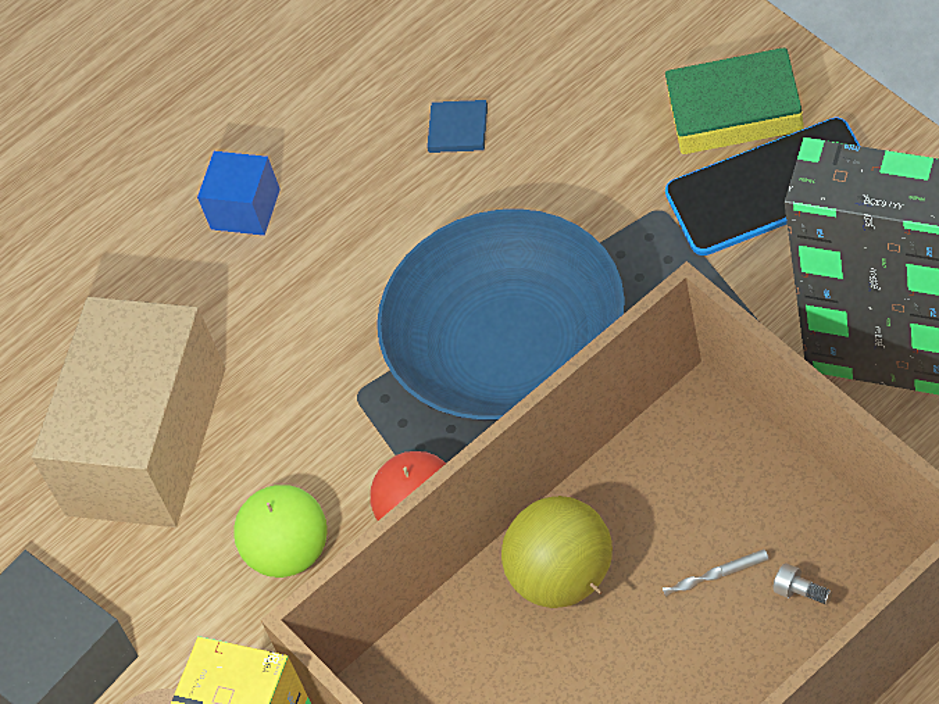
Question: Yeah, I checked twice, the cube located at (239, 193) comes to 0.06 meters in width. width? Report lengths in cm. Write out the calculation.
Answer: True size = 6.0 cm (as stated)
So the width is 6.0 cm.
